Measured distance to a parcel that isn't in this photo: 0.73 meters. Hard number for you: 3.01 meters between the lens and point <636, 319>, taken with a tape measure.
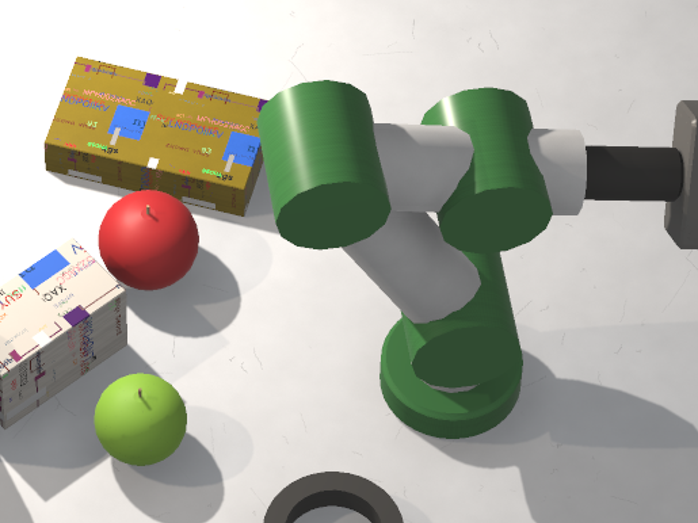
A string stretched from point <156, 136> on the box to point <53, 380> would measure 0.19 meters.
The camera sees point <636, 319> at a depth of 3.01 meters.
